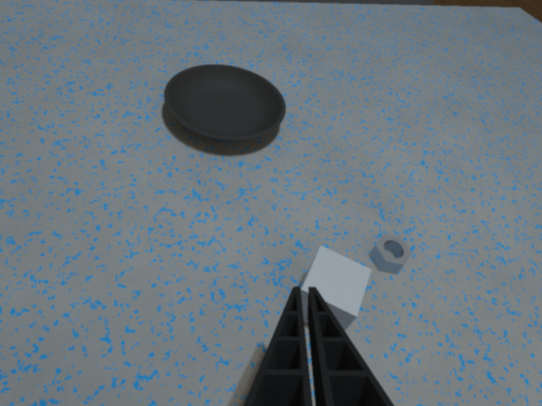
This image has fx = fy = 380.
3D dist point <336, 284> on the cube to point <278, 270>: 4.1 centimeters.
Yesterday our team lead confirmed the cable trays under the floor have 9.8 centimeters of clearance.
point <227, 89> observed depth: 29.9 centimeters.
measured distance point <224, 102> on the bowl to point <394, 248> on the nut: 16.1 centimeters.
